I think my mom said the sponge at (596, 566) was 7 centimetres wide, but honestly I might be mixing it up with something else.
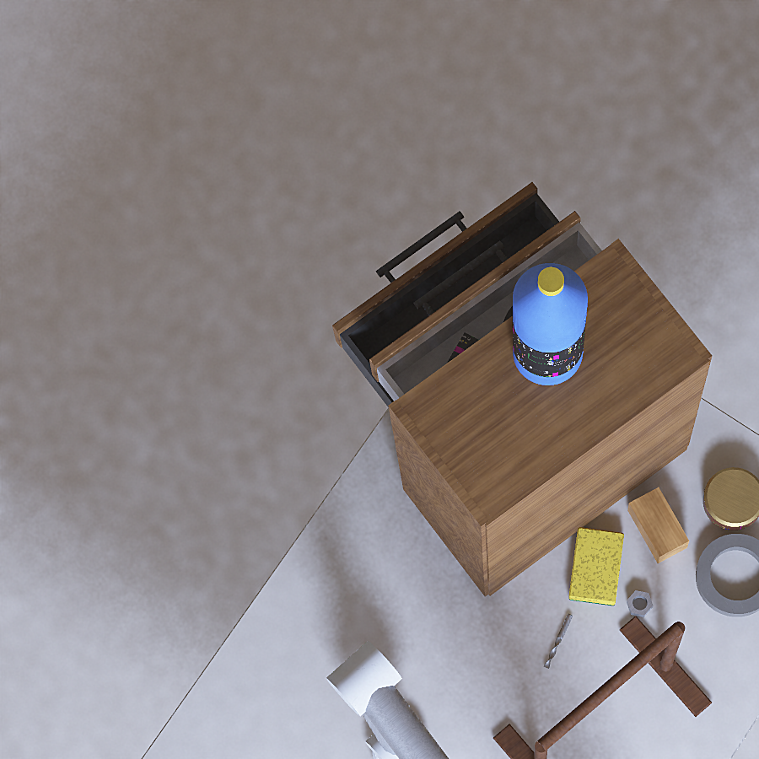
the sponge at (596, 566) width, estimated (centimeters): 6
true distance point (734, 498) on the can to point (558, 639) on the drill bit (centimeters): 31
